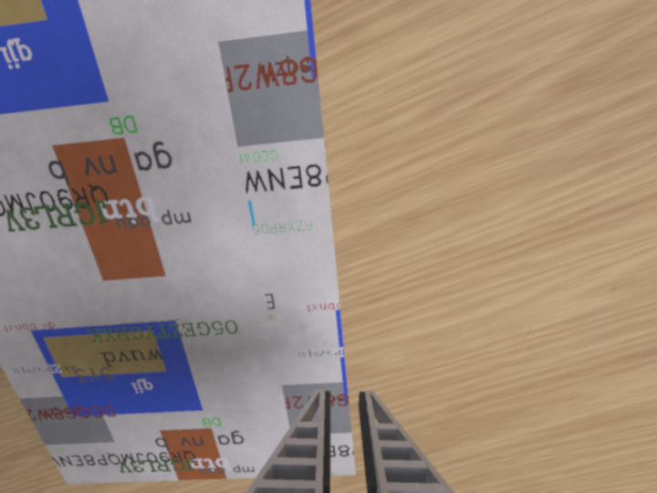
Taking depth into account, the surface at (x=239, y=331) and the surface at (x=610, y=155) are 7.8 in apart.
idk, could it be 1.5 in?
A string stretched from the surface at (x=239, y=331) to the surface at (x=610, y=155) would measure 7.8 in.
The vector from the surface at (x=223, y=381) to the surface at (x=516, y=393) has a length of 6.9 in.
